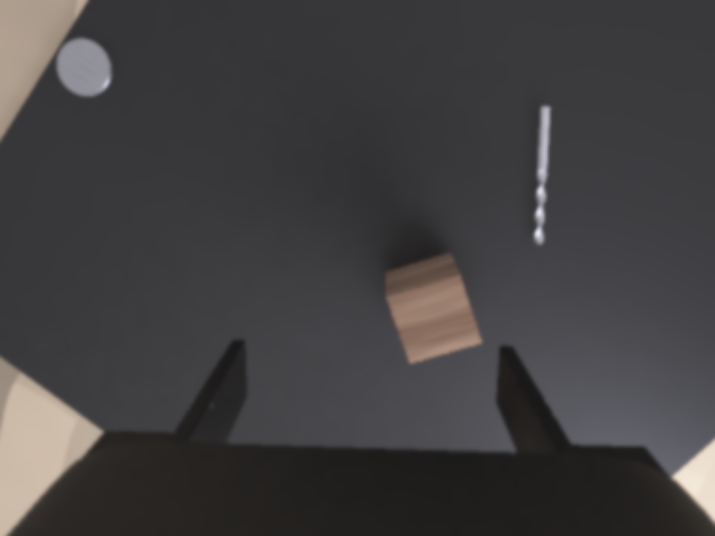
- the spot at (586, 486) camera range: 6.3 centimeters
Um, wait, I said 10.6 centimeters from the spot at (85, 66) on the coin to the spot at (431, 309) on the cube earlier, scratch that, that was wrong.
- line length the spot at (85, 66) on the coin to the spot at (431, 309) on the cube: 16.2 centimeters
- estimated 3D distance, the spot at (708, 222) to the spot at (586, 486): 17.8 centimeters
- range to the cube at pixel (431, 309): 18.5 centimeters
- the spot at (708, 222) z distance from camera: 19.6 centimeters
